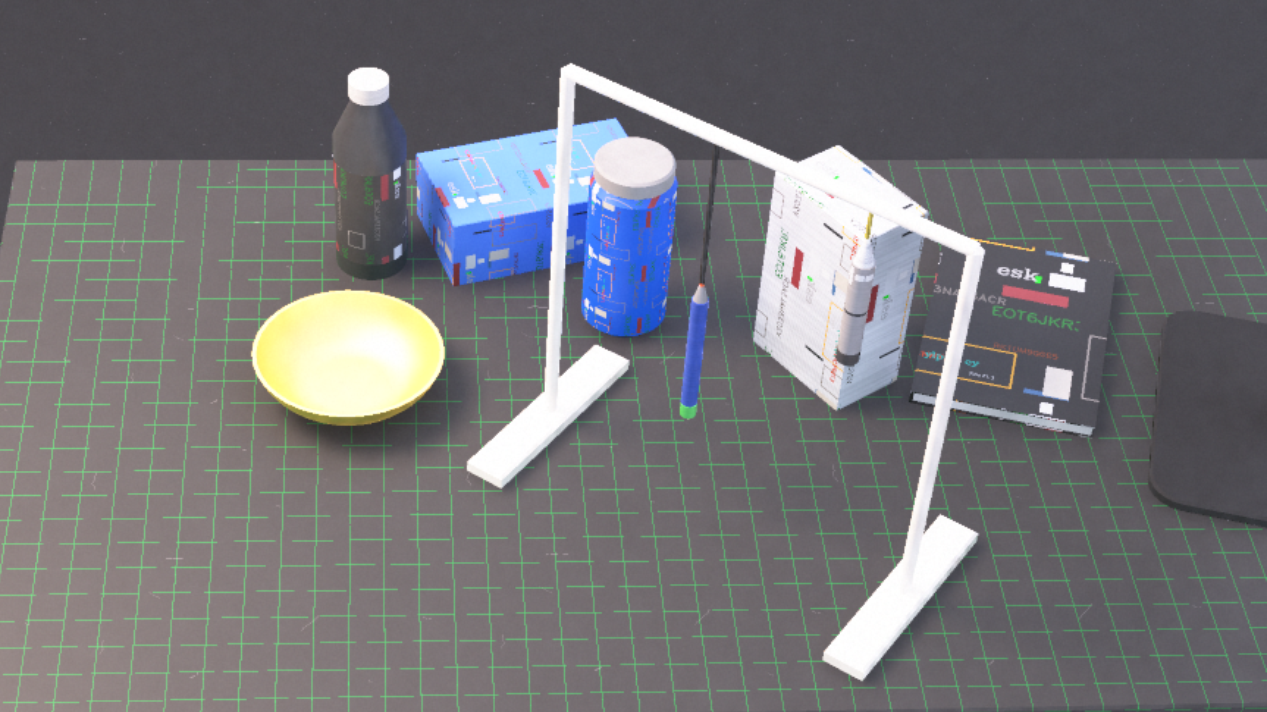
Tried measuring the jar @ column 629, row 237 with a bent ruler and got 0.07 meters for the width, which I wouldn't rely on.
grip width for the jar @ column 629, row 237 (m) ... 0.06
